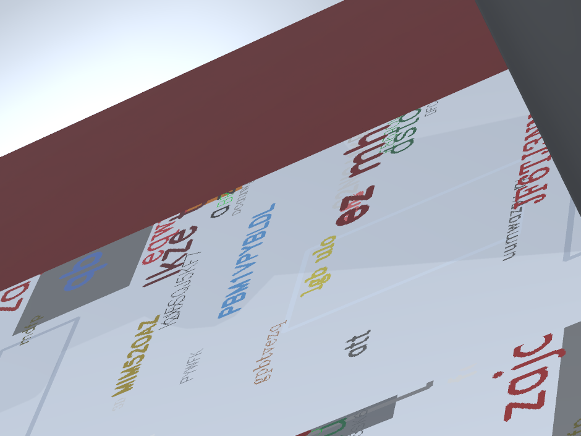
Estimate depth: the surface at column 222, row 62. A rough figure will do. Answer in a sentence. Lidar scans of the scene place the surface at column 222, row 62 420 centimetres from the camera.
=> The distance from the camera to the surface at column 222, row 62 is 420 centimetres.
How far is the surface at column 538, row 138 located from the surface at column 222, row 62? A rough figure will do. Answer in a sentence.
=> Measured point to point, the surface at column 538, row 138 and the surface at column 222, row 62 are 305 centimetres apart.
